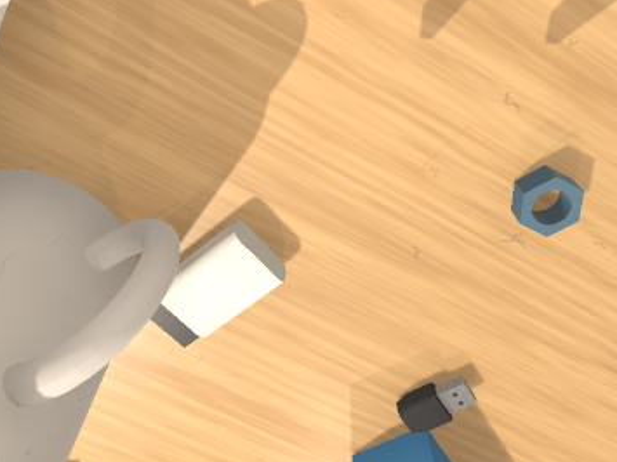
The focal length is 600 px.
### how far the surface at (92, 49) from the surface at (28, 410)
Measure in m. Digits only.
0.106

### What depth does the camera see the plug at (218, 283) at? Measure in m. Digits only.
0.207

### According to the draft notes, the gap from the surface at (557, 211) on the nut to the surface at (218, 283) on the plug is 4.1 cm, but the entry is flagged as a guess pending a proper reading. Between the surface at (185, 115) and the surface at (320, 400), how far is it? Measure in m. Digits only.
0.131

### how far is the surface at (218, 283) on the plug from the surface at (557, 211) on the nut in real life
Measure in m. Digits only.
0.118

